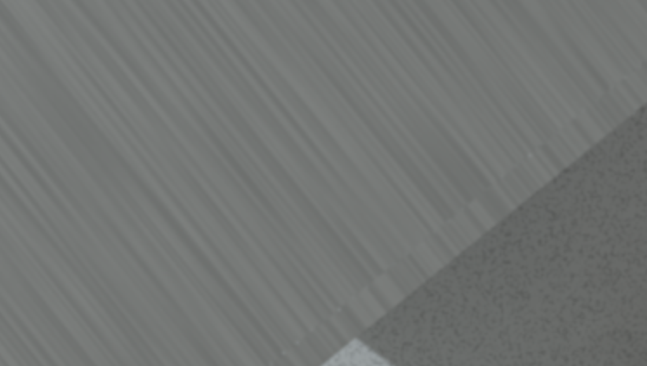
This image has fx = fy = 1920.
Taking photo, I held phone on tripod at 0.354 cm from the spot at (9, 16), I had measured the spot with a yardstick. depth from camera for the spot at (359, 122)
About 0.352 m.
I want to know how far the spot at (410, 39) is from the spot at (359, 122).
About 0.018 m.
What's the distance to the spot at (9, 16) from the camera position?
About 0.354 m, going by the photo. Is 0.354 cm a typo?
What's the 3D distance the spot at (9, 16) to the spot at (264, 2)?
About 0.047 m.
